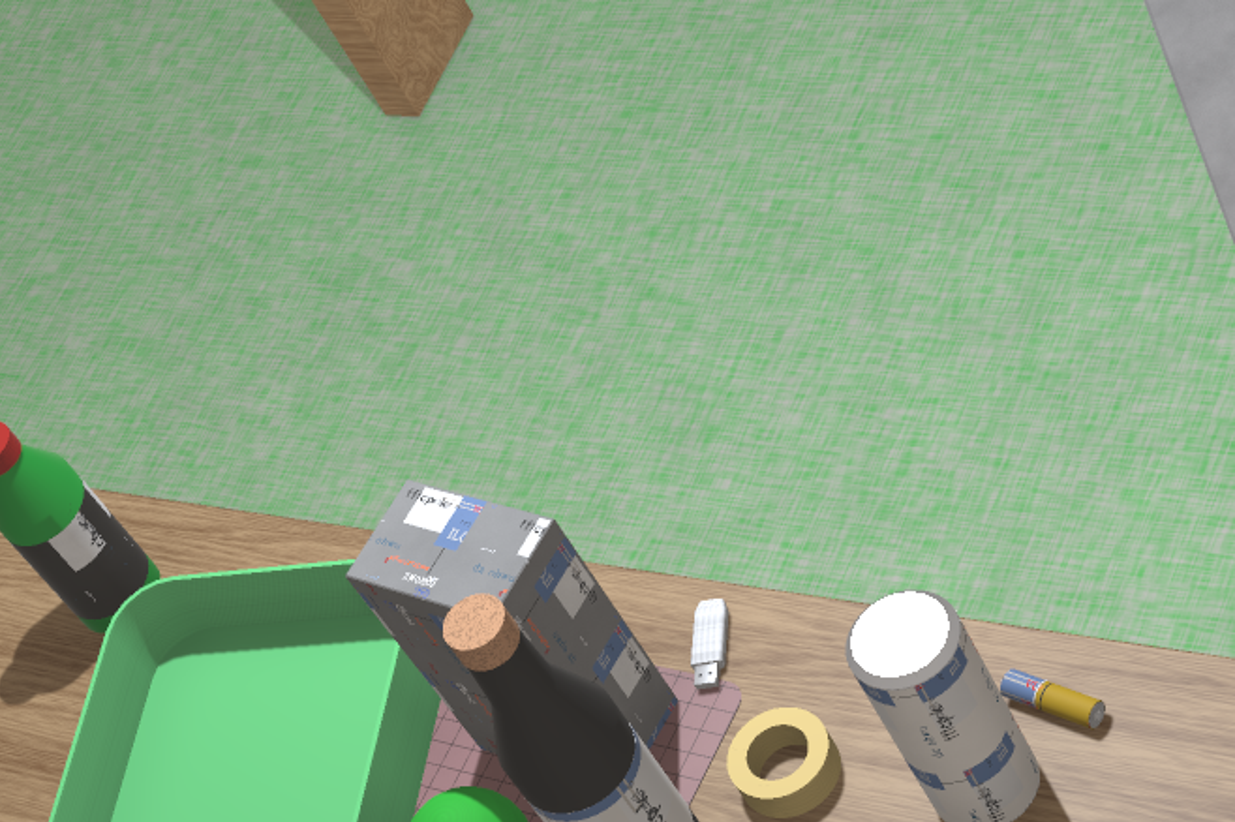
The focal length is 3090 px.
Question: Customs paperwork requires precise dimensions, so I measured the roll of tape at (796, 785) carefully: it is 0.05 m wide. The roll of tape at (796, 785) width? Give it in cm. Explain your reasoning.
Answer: Physical size = 5.0 cm (from the question)
Answer: 5.0 cm
